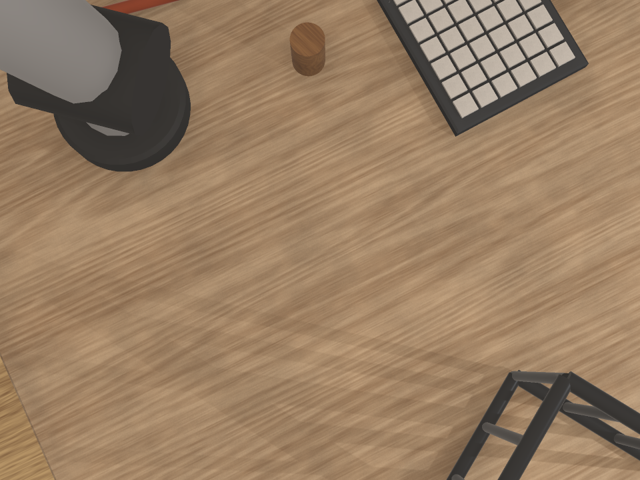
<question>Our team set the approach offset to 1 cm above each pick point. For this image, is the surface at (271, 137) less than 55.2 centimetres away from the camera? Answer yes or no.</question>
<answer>no</answer>
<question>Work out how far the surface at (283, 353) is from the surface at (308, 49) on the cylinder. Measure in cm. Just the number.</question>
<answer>25.2</answer>
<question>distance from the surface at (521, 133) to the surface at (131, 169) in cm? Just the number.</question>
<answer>33.6</answer>
